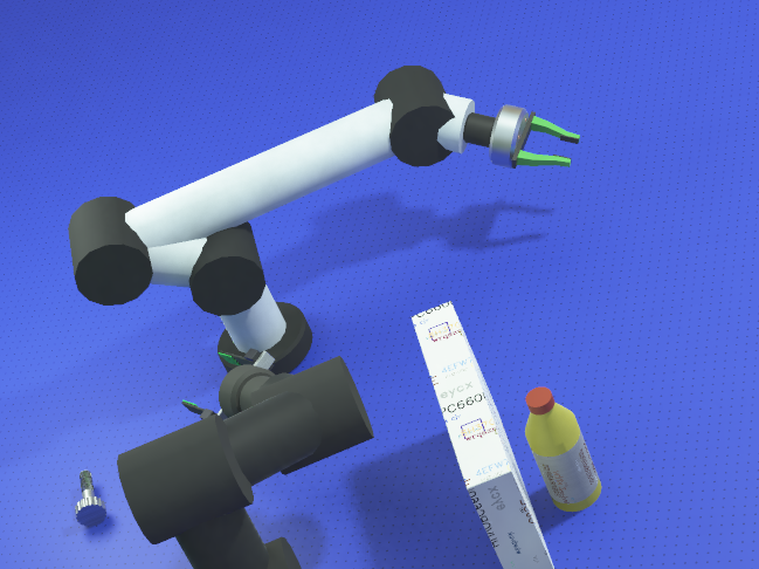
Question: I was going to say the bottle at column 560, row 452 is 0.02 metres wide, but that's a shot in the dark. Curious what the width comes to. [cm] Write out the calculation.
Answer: Depth ≈ 204.5 cm
Edge pixels: (534, 458), (583, 439)
Size in pixels = √((583 − 534)² + (458 − 439)²) = 53 px
Focal length ≈ 1830 px
Physical size = depth × size in pixels / focal length = 204.5 × 53 / 1830 = 5.9 cm
